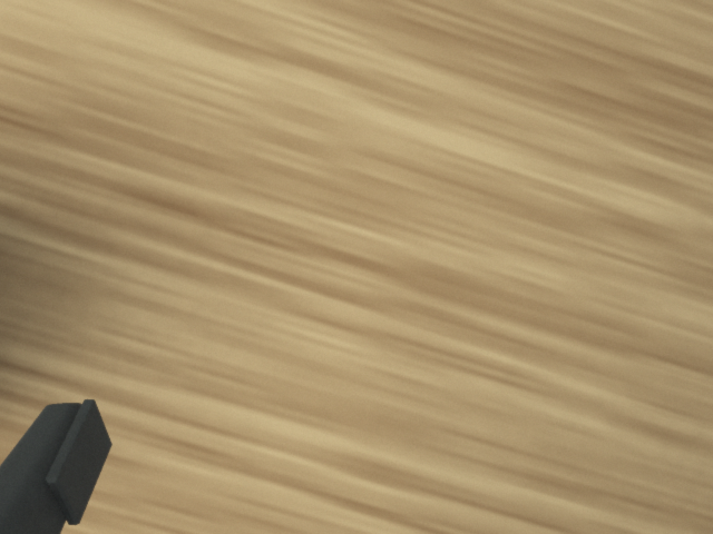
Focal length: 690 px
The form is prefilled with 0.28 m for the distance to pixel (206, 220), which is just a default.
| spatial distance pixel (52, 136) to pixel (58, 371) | 0.08 m |
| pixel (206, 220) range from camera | 0.23 m |
